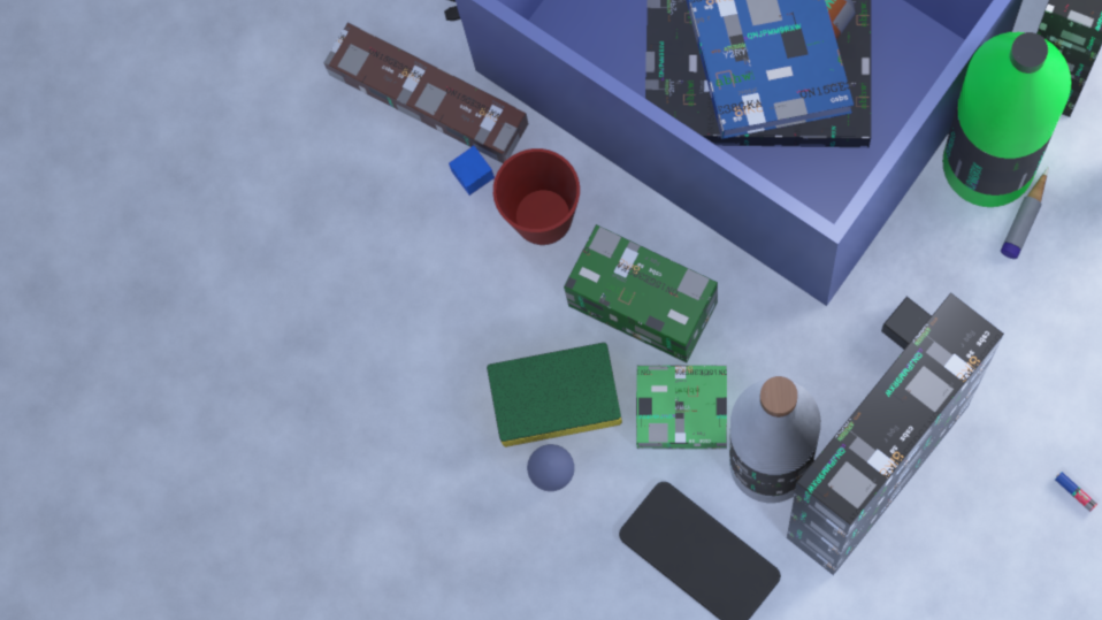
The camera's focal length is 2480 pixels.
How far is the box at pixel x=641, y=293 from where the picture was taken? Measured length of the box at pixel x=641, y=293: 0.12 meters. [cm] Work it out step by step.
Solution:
Real size = 12.0 cm, as given
Endpoints: (576, 262), (705, 324)
Size in the image = √((705 − 576)² + (324 − 262)²) = 143 px
Distance = focal length × real size ÷ size in the image = 2480 × 12.0 ÷ 143 = 208.1 cm
